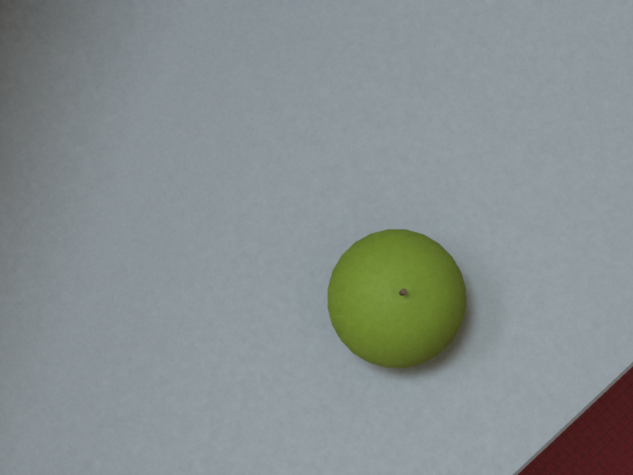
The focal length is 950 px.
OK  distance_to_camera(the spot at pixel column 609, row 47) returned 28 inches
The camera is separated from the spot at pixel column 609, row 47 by 28 inches.
